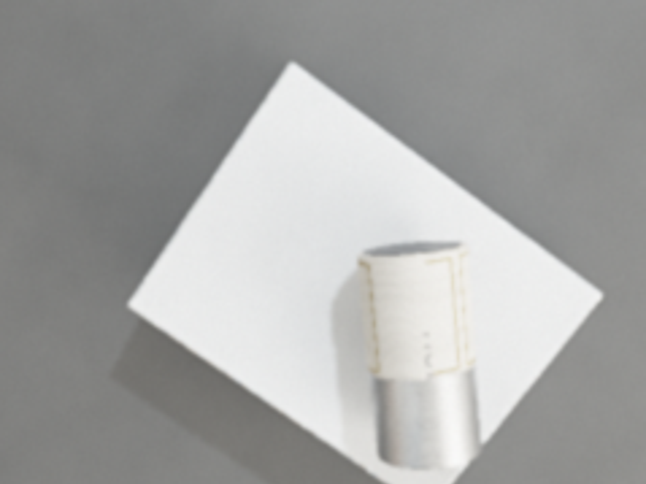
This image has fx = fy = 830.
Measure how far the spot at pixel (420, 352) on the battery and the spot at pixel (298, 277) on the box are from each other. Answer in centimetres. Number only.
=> 4.1
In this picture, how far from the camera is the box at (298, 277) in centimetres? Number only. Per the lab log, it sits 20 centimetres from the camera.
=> 20
